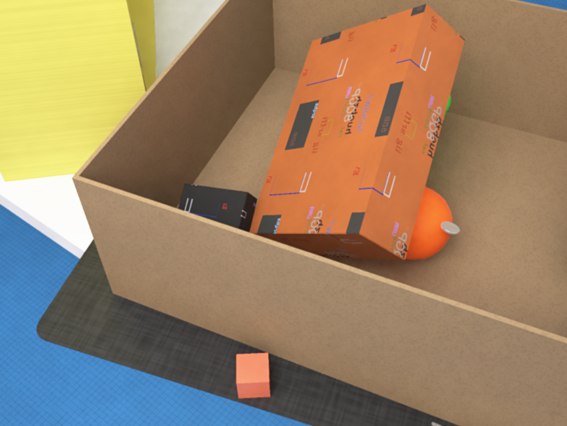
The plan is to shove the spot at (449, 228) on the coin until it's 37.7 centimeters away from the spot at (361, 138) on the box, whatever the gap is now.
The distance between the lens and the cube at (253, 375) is 61.9 centimeters.
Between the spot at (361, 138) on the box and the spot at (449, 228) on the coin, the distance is 13 centimeters.
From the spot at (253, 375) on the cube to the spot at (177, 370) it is 8.1 centimeters.
